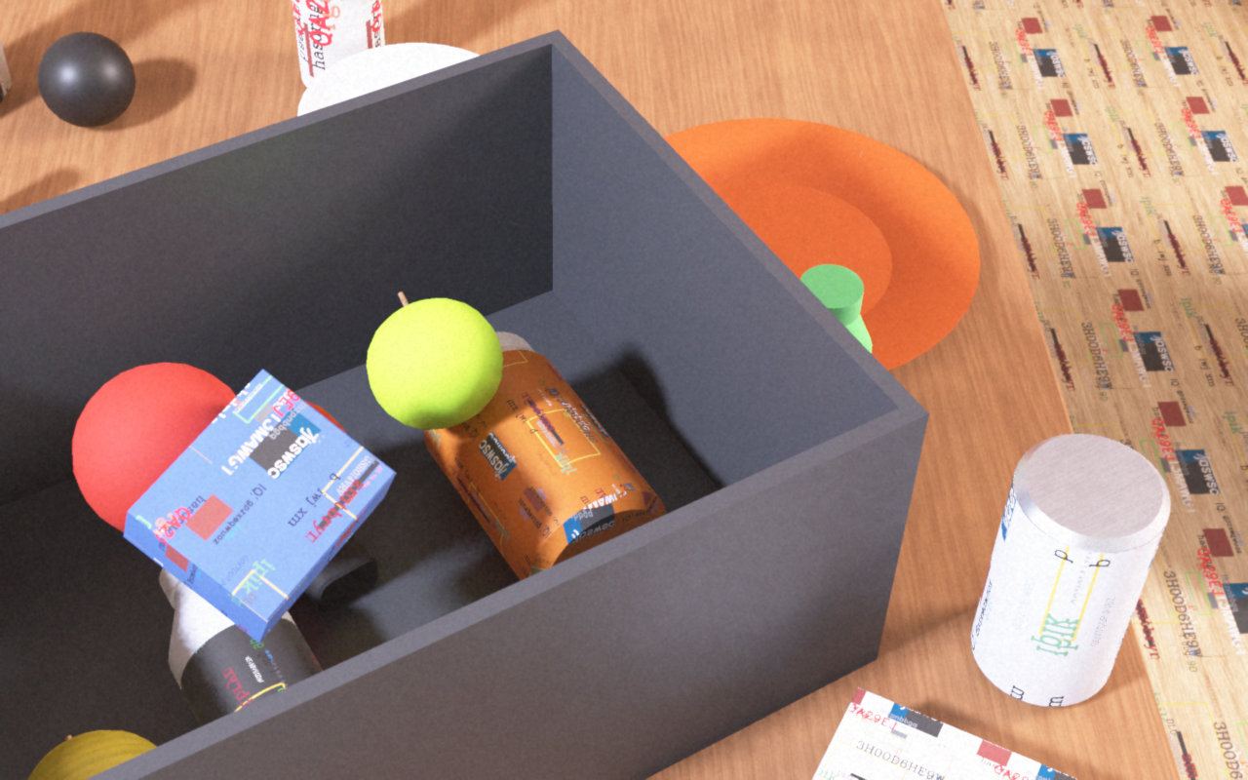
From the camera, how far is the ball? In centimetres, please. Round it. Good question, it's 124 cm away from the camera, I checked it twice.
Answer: 124 cm
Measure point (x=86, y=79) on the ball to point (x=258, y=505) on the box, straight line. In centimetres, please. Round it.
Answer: about 52 cm
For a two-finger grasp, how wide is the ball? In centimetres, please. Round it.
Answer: about 6 cm
